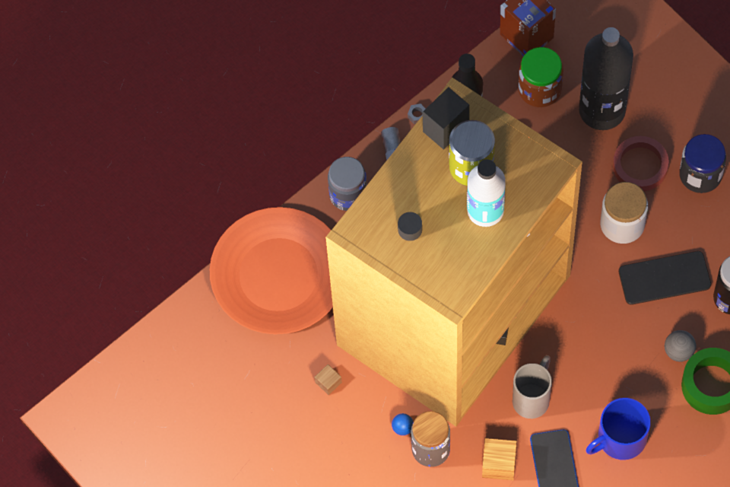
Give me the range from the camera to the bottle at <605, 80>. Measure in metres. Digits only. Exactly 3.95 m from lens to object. 3.95
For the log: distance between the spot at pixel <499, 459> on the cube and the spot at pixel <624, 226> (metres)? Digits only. 0.37
